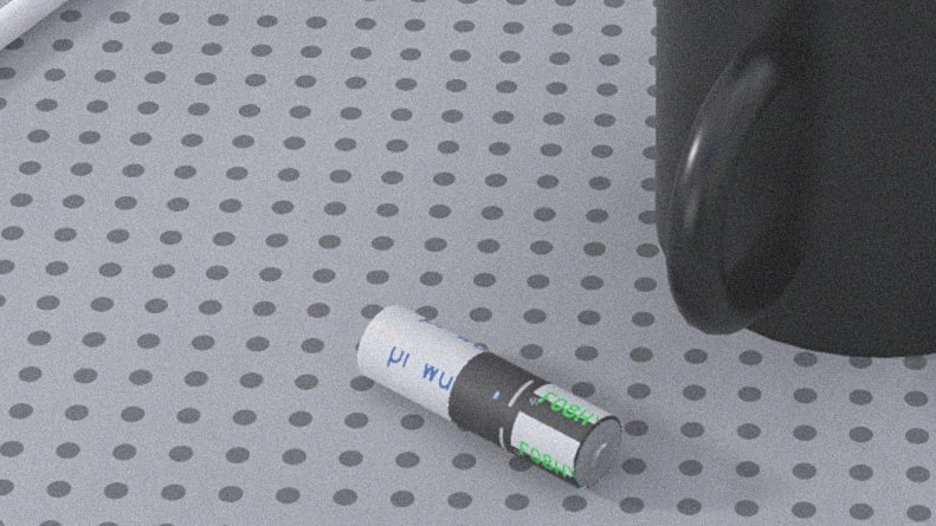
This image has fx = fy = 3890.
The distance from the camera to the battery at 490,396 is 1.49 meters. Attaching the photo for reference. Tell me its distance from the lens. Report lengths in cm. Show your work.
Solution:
Distance = 149.0 cm, as given
There's nothing to calculate: the depth is 149.0 cm.
